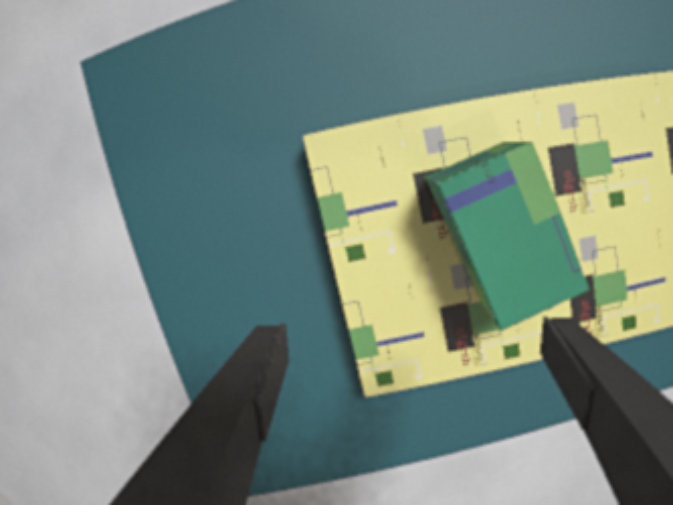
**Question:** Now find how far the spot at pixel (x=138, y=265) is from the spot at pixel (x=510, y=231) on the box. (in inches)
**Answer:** 9.2 inches

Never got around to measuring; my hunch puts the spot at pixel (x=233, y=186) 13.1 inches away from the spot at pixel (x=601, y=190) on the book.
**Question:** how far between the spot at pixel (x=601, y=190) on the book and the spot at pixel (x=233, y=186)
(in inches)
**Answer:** 8.5 inches

